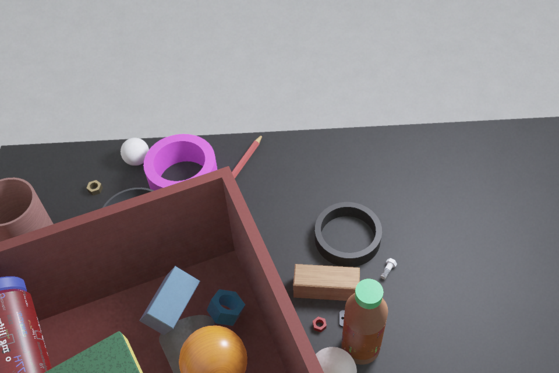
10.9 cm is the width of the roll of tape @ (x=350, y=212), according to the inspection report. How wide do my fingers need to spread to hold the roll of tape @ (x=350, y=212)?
10.9 cm
